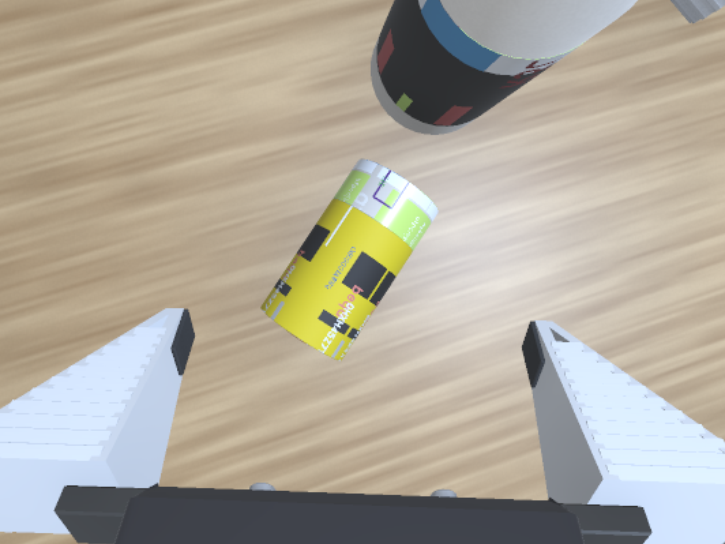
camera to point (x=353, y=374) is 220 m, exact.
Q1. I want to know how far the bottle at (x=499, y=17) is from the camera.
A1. 116 mm

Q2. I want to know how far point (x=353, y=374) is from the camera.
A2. I think there's been a mix-up: it looks like 215 mm, not 220 m.

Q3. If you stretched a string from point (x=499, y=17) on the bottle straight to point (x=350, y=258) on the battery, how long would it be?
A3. 86 mm

